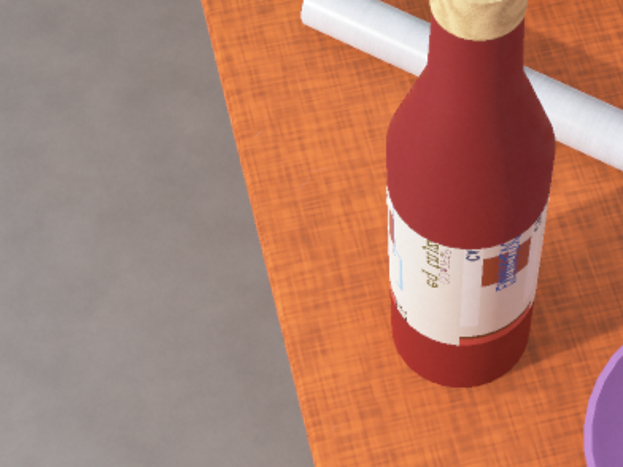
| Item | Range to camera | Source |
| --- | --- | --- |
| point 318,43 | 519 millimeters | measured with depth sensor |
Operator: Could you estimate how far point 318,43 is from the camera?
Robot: 519 millimeters
